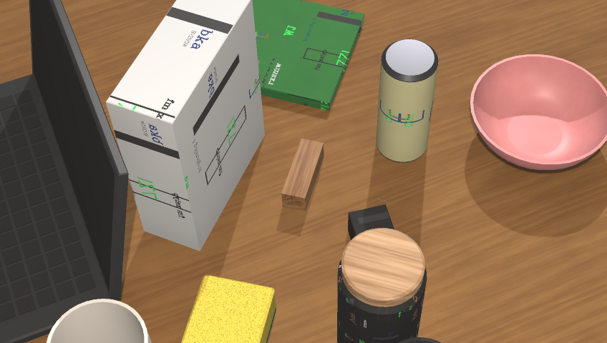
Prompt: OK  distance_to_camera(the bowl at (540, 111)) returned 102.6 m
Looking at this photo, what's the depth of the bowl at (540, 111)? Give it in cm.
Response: Roughly 102.6 centimetres. The 102.6 m figure must have the wrong number or unit.

